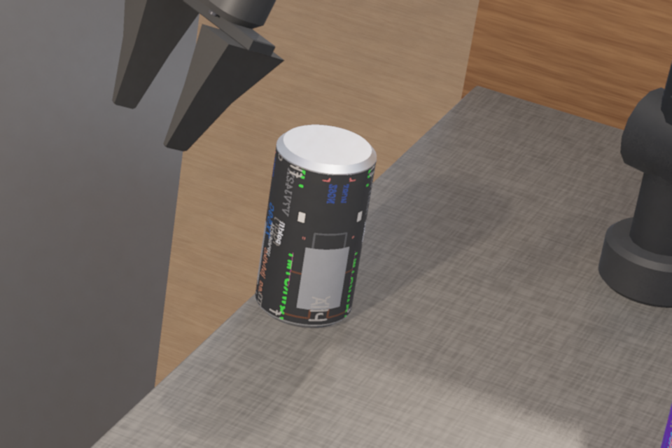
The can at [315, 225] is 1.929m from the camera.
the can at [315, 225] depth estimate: 1.929m.
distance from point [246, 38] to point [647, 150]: 0.734m.
